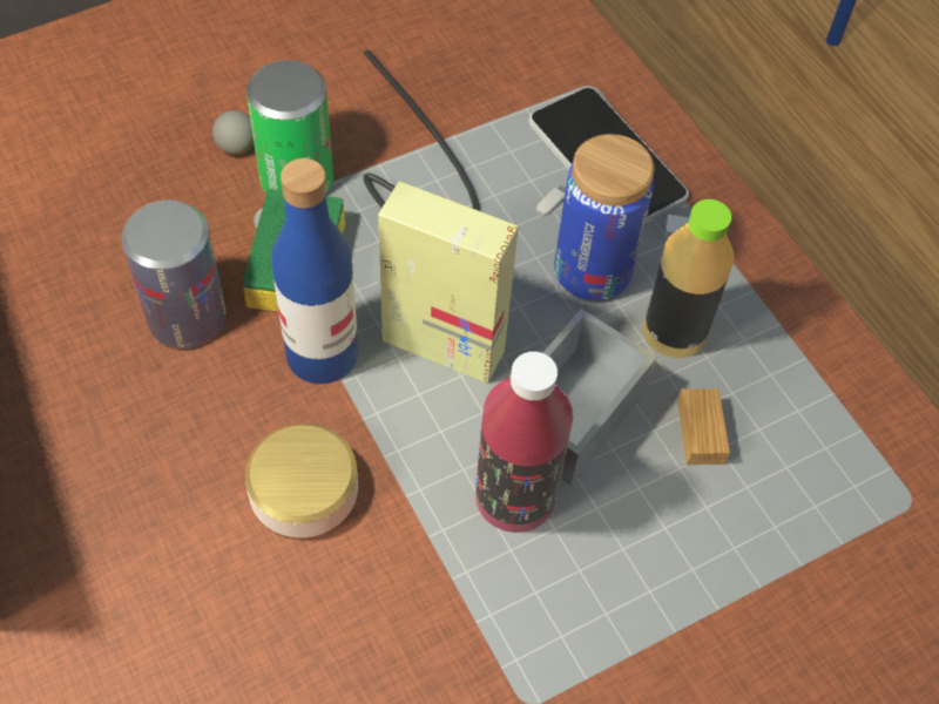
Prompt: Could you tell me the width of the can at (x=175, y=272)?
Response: 6.4 cm.

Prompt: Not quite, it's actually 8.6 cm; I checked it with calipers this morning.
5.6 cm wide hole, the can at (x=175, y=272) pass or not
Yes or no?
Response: No.

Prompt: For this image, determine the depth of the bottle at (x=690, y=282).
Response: 136.3 cm.

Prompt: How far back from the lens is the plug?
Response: 159 cm.

